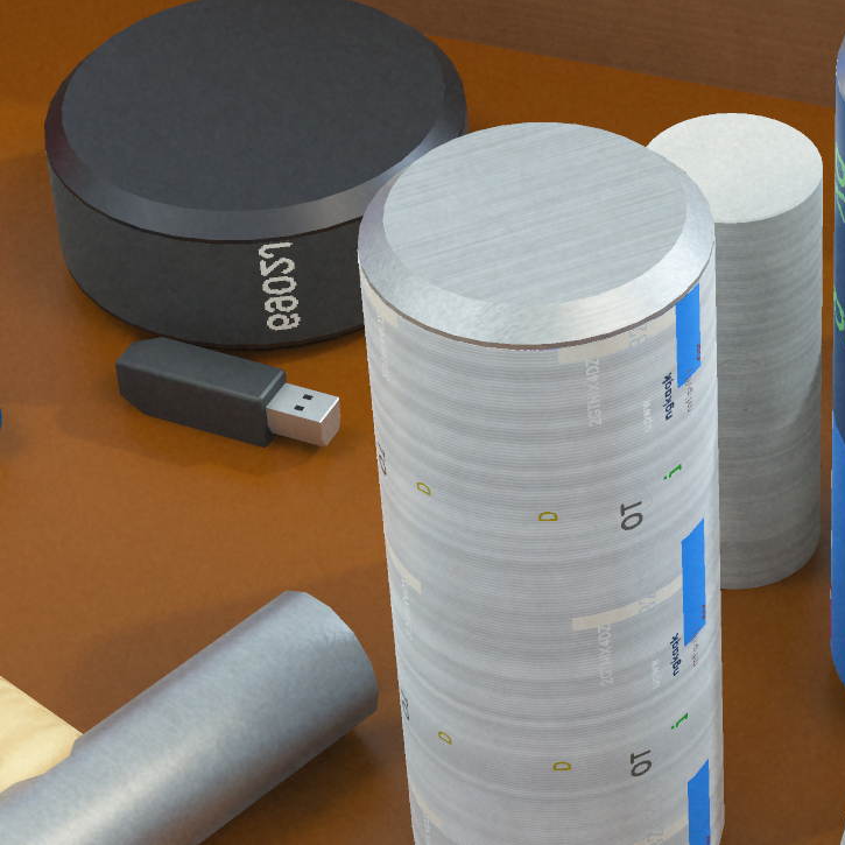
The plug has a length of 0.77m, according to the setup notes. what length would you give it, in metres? It looks closer to 0.046m, so I'd double-check that 0.77m.
